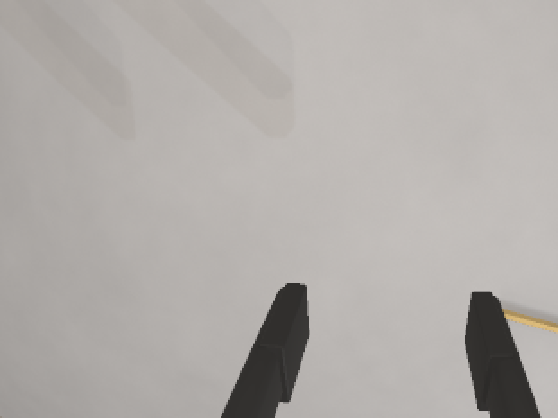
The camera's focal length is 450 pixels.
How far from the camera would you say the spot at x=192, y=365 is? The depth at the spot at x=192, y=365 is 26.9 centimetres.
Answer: 26.9 centimetres
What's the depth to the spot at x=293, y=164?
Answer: 21 centimetres
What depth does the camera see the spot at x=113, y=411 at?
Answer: 31 centimetres
